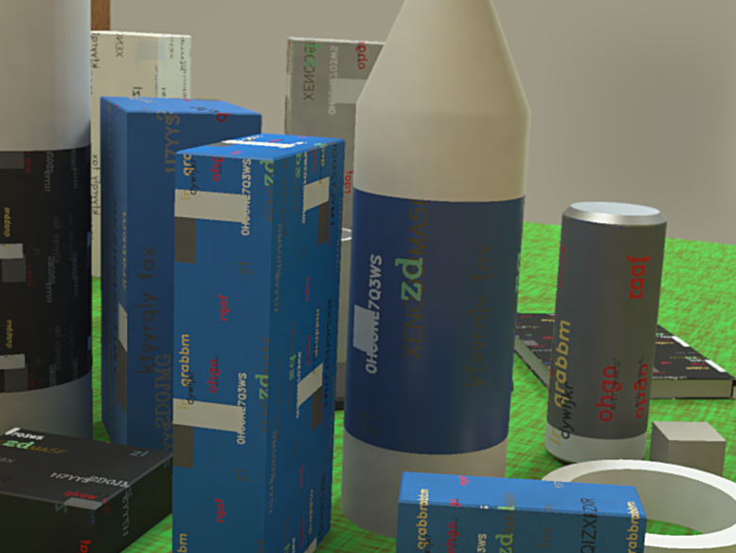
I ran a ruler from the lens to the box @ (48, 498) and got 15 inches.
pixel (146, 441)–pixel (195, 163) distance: 6.3 inches
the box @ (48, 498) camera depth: 15 inches
